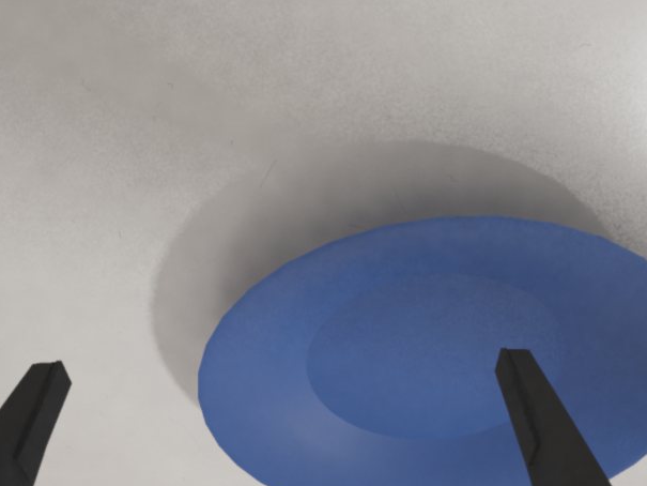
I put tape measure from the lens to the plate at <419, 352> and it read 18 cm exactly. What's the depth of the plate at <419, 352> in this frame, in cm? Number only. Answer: 18
